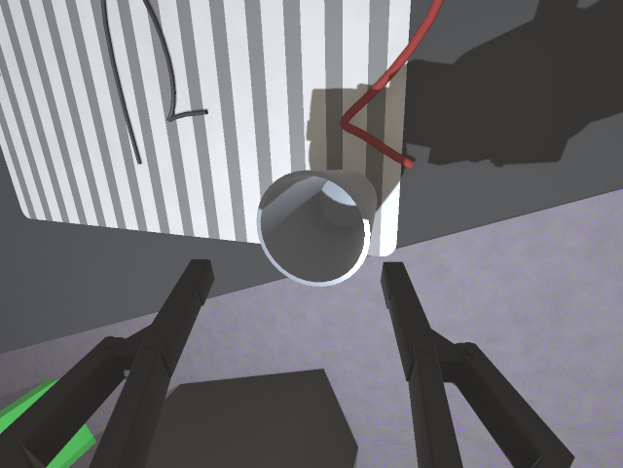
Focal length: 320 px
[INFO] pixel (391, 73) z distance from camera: 23cm.
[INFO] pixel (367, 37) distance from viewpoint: 23cm.
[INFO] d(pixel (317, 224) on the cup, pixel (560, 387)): 113cm.
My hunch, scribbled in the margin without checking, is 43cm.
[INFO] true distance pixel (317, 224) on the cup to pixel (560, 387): 113cm.
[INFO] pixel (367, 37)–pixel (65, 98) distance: 33cm.
